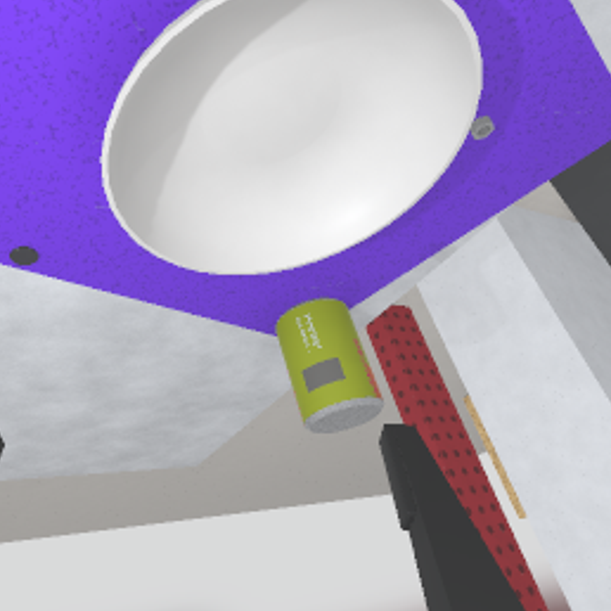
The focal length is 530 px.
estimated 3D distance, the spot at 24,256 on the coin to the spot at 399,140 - 26 cm
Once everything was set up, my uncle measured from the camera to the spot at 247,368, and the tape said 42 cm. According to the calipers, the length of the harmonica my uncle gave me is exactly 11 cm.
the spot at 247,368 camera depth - 42 cm
